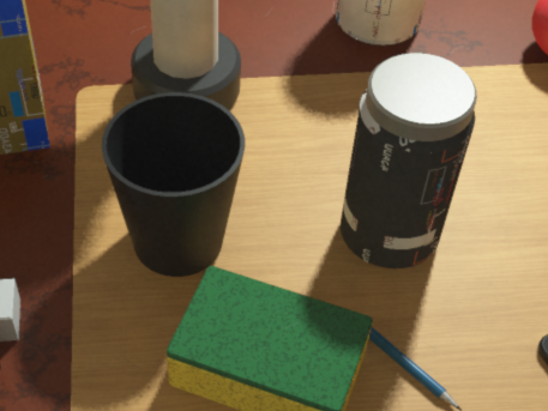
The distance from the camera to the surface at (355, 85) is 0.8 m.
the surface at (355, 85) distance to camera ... 0.8 m
